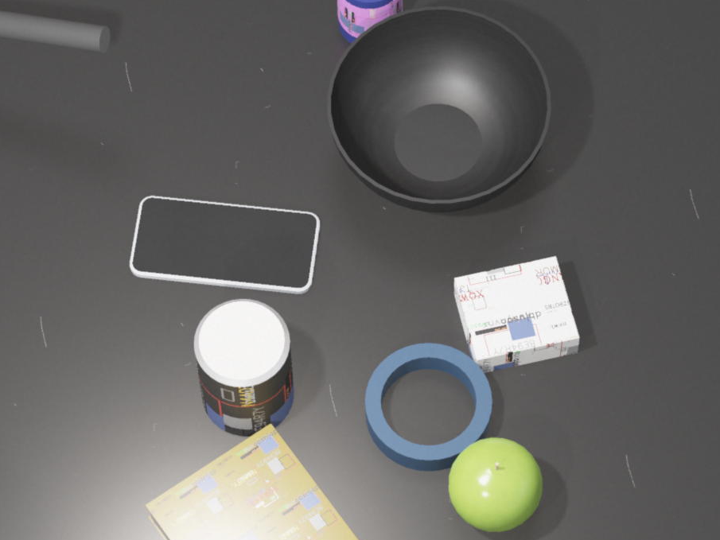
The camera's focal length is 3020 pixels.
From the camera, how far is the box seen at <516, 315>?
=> 2.42 metres
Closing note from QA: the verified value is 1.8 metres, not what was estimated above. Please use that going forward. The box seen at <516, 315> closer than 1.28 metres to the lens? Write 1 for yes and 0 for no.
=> 0
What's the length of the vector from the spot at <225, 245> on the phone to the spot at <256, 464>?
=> 0.15 metres
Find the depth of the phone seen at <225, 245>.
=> 1.84 metres
